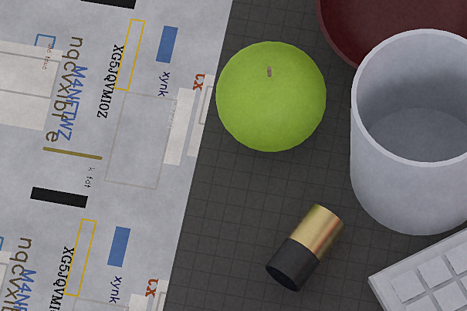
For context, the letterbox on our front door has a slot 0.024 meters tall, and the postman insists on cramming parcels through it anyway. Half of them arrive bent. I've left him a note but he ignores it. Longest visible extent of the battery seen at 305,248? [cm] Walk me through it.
Distance from the camera: about 128.2 cm
Opposite edges: (278, 282), (331, 212)
Apparent size = sqrt((331 - 278)^2 + (282 - 212)^2) = 88 px
Focal length: about 2080 px
True size = distance from the camera * apparent size / focal length = 128.2 * 88 / 2080 = 5.4 cm
